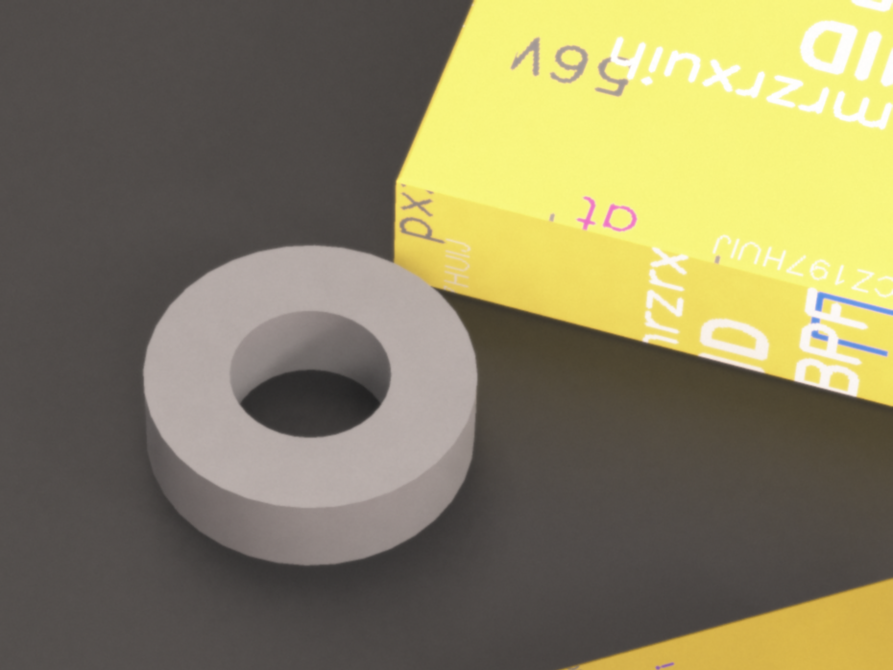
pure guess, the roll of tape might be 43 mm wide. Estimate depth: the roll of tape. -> 813 mm.
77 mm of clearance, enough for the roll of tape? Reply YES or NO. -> YES.
